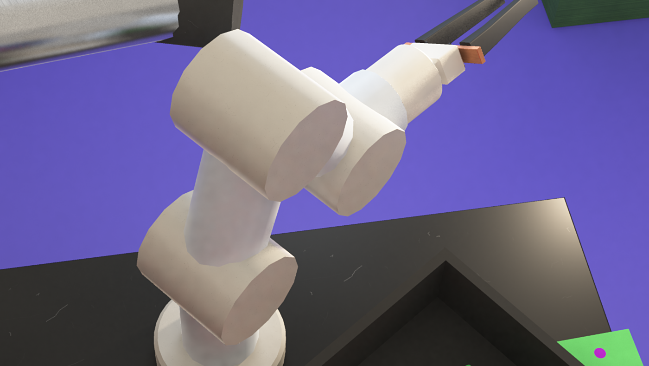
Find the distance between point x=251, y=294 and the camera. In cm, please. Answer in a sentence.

Point x=251, y=294 sits about 116.8 centimeters away.

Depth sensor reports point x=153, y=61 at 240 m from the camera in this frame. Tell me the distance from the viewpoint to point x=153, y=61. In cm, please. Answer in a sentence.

About 239.5 centimeters, going by the photo. Is 240 m a typo?

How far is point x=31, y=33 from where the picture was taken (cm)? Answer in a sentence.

Point x=31, y=33 sits about 112.5 centimeters away.

